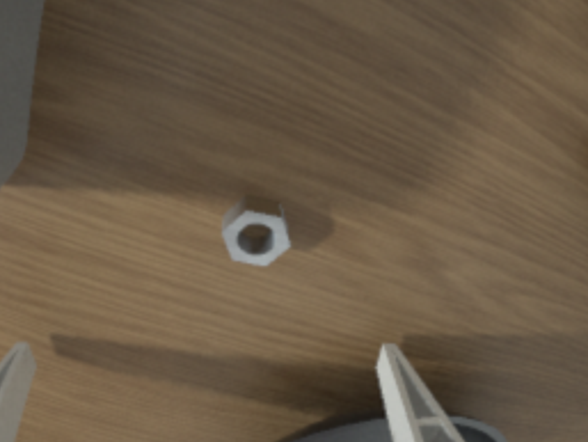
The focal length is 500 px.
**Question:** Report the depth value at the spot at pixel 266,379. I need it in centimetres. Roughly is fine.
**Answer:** Approximately 14 cm.

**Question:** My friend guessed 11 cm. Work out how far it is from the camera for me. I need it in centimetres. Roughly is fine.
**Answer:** Approximately 14 cm.

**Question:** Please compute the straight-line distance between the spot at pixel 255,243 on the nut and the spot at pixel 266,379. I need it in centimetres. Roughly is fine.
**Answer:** Approximately 5 cm.

